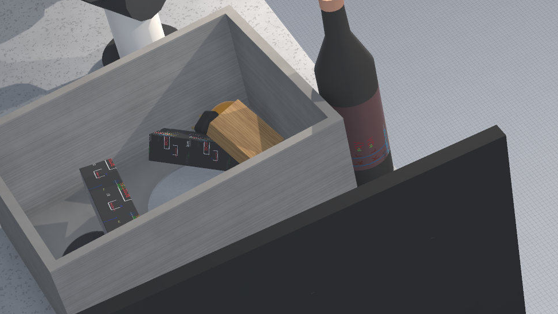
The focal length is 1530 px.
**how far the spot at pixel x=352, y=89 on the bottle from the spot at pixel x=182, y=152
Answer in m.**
0.27 m

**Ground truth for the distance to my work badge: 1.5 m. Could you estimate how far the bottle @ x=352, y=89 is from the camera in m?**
1.89 m

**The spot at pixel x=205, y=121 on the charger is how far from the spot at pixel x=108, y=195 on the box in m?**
0.18 m

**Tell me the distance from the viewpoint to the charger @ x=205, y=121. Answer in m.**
2.03 m

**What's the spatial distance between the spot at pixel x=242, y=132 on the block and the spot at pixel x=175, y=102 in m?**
0.19 m

